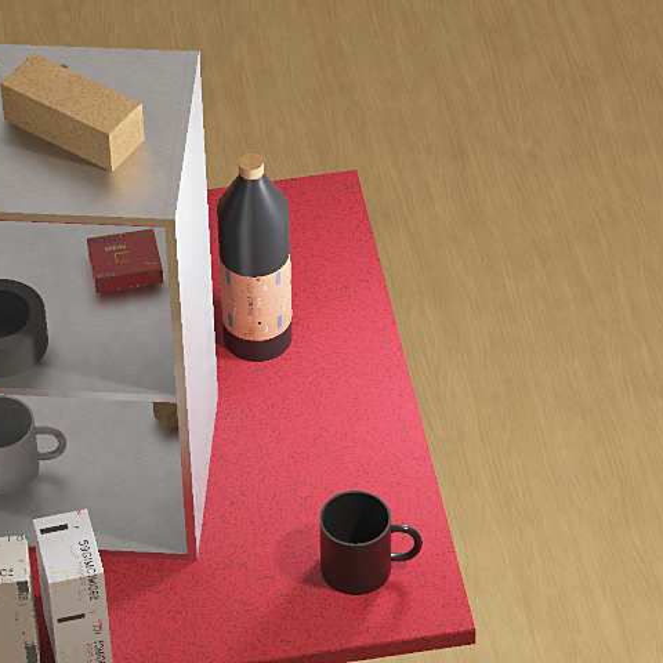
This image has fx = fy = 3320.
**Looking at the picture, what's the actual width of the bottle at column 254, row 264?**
0.3 ft.

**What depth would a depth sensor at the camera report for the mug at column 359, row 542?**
13.1 ft.

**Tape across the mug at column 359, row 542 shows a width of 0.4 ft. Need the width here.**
0.4 ft.

